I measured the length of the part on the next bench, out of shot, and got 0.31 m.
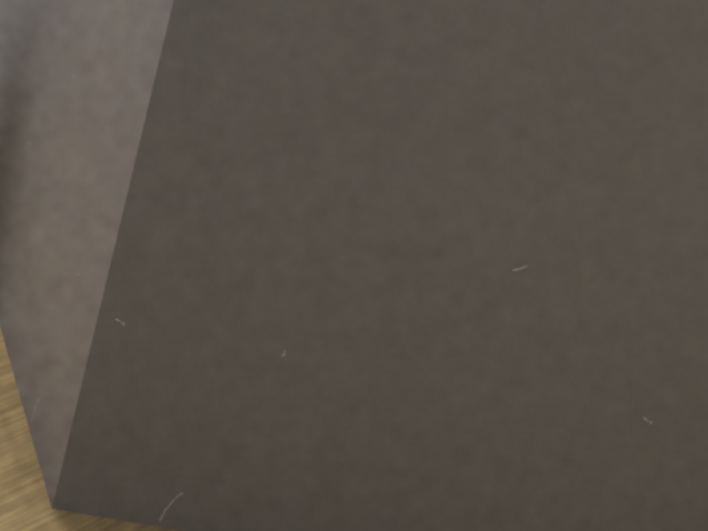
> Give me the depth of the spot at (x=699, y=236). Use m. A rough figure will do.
0.54 m.
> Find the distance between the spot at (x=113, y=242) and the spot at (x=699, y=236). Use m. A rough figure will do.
Roughly 0.1 m.
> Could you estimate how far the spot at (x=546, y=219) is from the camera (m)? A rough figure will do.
0.54 m.
